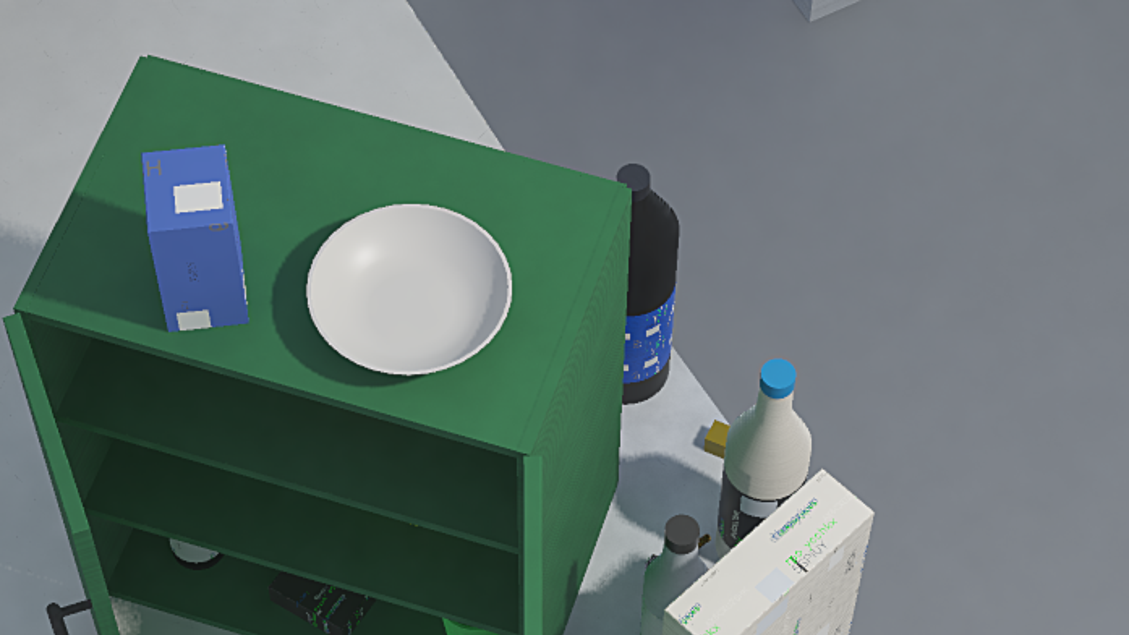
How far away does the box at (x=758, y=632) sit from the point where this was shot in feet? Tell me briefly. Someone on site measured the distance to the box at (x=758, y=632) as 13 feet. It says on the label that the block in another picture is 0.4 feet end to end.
Relative to the camera, the box at (x=758, y=632) sits at a depth of 13 feet.
